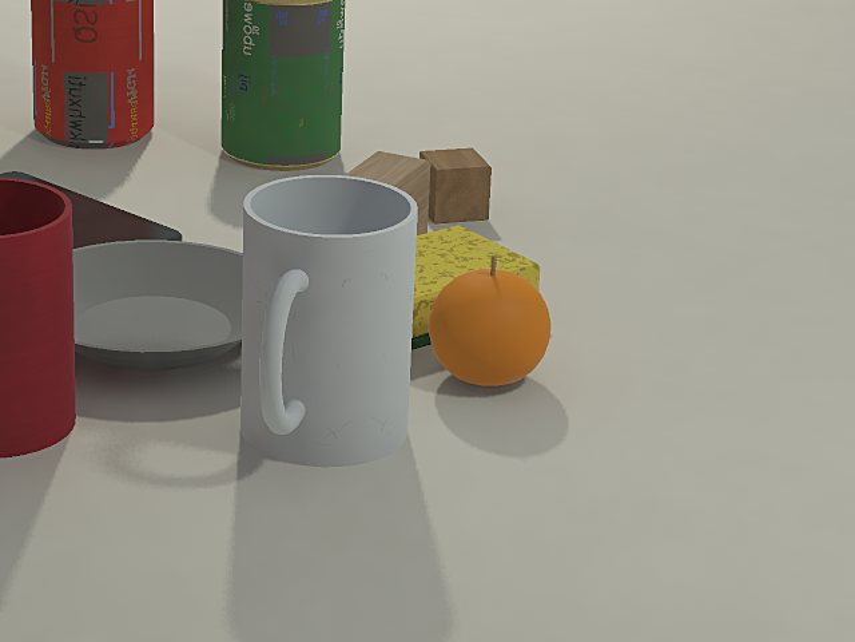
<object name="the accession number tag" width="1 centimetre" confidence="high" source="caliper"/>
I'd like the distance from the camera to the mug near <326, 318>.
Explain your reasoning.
Real size ~ 7.7 cm
Edges: (243, 319), (412, 322)
Size in the image = sqrt((412 - 243)**2 + (322 - 319)**2) = 169 px
Focal length ~ 2320 px
Depth = focal length * real size / size in the image = 2320 * 7.7 / 169 = 105.7 cm
